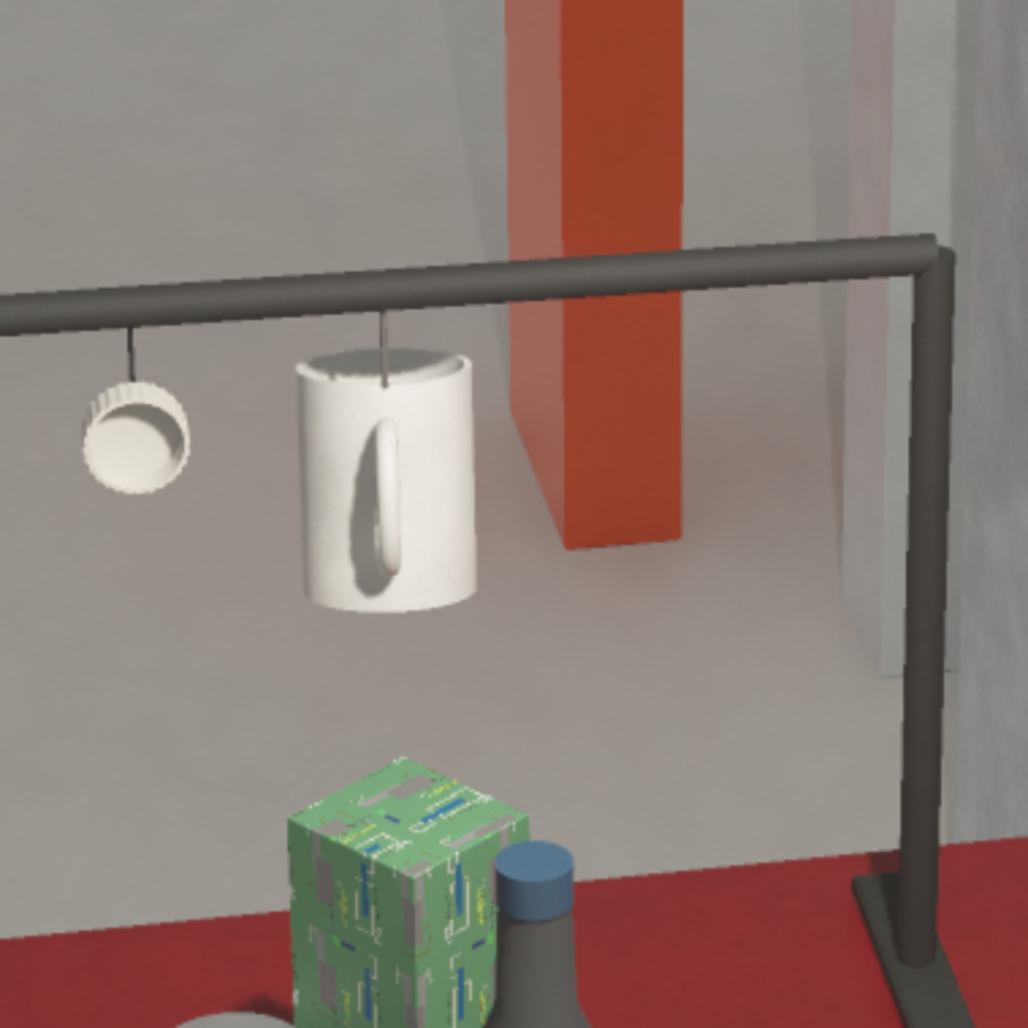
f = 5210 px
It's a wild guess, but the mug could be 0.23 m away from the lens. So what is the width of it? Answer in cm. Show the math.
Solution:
Depth ≈ 230.7 cm
Opposite edges: (299, 482), (473, 477)
Span in pixels = √((473 - 299)² + (482 - 477)²) = 174 px
Real span = depth × span in pixels / focal length = 230.7 × 174 / 5210 = 7.7 cm
